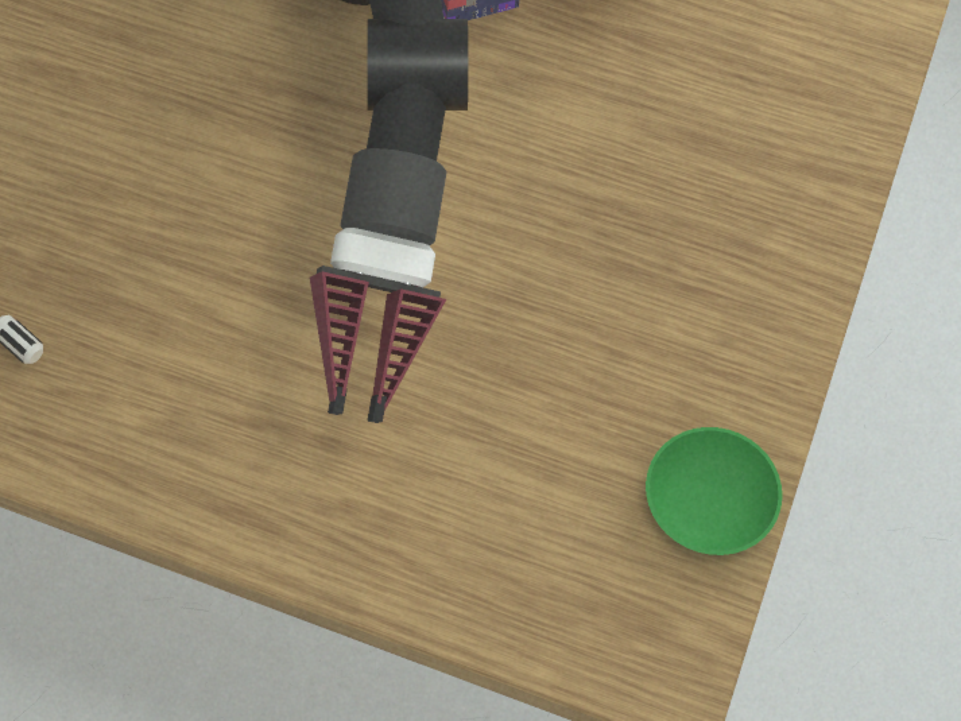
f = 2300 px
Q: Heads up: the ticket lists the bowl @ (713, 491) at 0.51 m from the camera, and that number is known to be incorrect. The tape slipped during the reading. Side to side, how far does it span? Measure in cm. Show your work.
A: Depth ≈ 171.6 cm
Opposite edges: (646, 491), (781, 491)
Size in pixels = 781 - 646 = 135 px
Physical size = depth · size in pixels / focal length = 171.6 · 135 / 2300 = 10.1 cm
